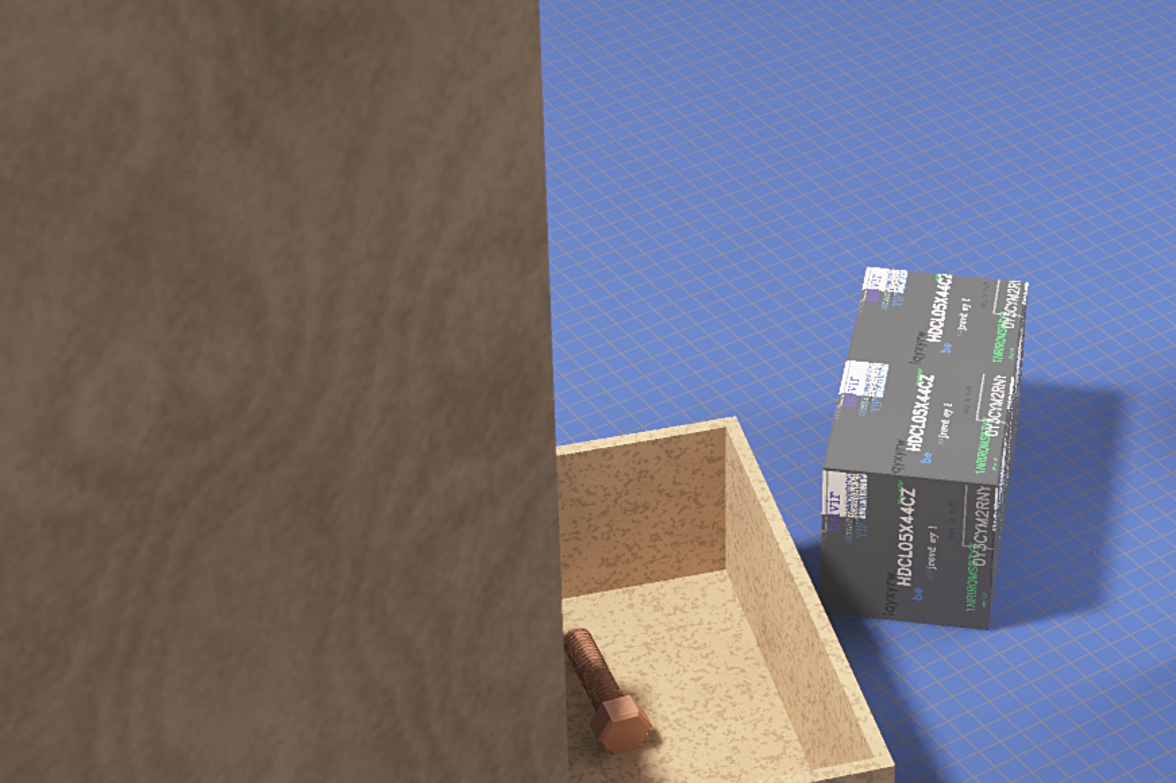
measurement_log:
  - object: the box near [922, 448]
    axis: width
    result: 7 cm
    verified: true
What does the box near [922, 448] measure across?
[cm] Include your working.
Physical size = 7.0 cm (from the question)
So the width is 7.0 cm.
